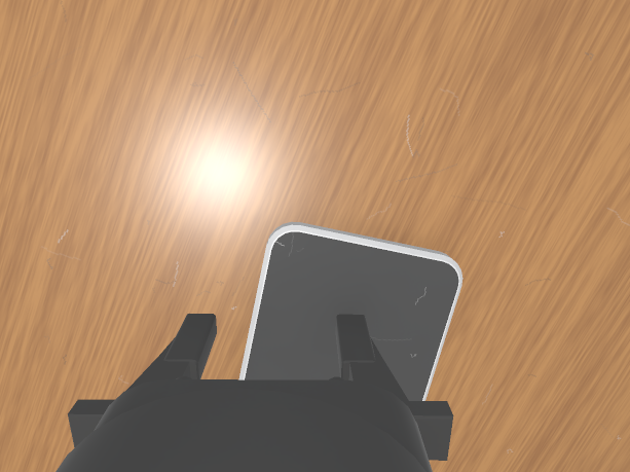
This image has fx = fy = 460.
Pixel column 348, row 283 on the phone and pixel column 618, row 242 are 0.1 meters apart.
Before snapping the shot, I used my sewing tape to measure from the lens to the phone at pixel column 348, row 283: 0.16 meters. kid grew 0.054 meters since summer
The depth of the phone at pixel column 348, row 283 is 0.16 meters.
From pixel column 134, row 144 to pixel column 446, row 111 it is 0.11 meters.
